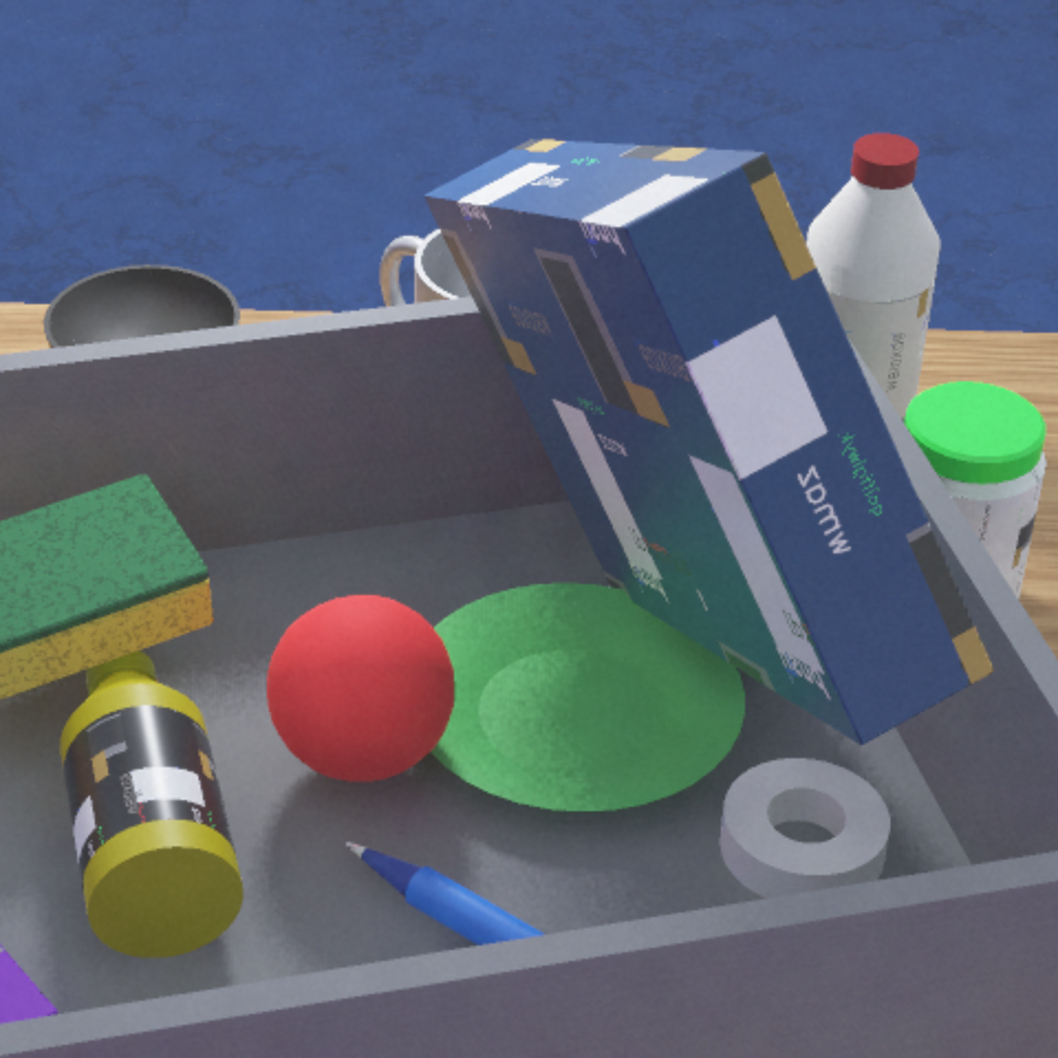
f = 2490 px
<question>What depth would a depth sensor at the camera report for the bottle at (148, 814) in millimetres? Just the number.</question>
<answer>963</answer>
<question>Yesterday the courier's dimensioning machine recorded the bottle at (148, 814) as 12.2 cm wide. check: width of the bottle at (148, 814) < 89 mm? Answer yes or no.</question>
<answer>No.</answer>
